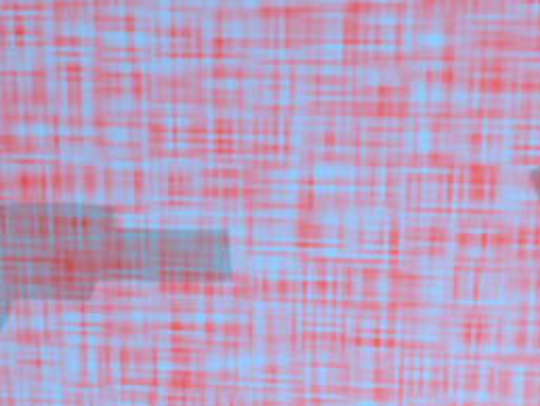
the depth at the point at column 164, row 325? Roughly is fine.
About 23 cm.
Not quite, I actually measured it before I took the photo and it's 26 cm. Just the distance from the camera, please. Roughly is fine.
26 cm.
